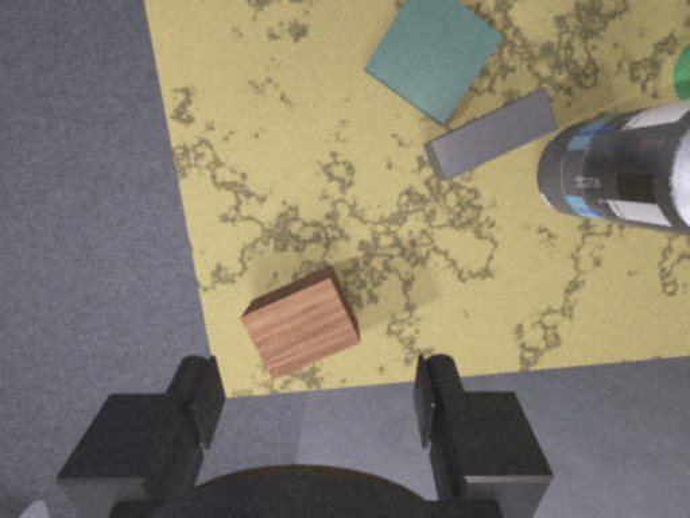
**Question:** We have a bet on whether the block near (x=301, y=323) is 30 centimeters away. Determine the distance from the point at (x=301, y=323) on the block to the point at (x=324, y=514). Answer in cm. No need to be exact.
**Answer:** roughly 19 centimeters

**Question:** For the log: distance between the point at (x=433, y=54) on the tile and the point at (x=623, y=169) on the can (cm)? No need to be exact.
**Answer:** roughly 14 centimeters

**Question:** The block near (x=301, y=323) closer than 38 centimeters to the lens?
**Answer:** yes

